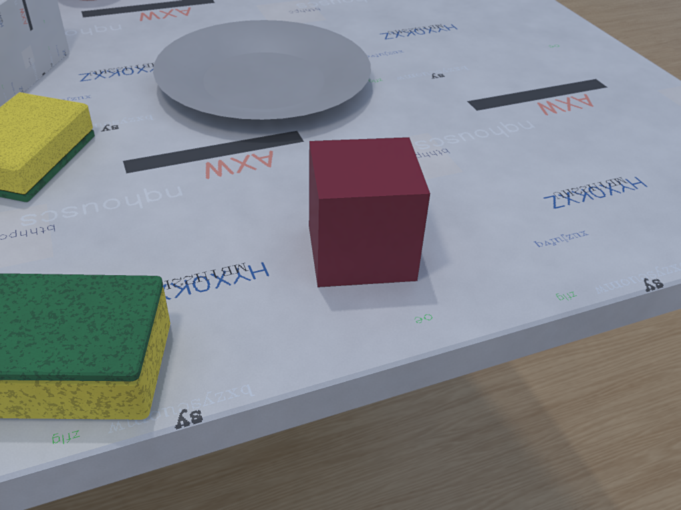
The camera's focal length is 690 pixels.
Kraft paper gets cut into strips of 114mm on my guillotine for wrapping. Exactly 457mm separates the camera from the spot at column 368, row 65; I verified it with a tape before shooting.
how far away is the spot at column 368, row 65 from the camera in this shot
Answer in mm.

457mm

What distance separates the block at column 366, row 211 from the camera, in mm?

Approx. 291mm

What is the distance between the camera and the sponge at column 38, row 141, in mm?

Approx. 361mm

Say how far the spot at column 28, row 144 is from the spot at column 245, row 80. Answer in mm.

Approx. 152mm

